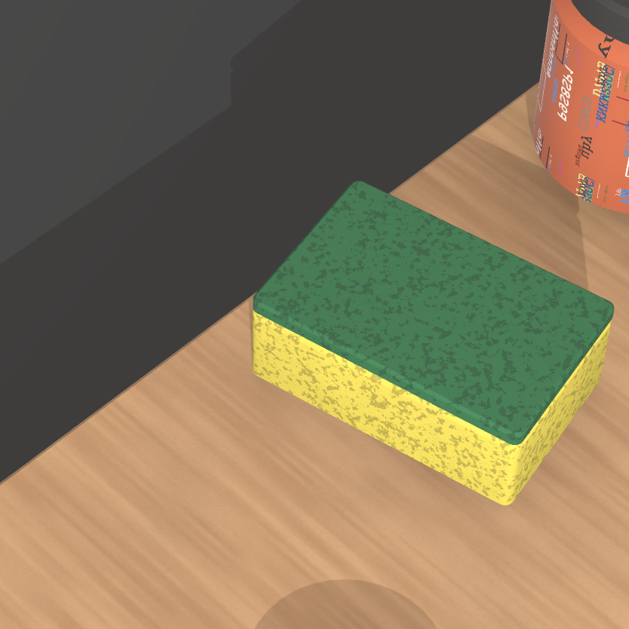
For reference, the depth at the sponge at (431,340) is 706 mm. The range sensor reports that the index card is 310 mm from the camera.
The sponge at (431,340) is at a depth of 706 mm.
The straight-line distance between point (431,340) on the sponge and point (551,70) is 121 mm.
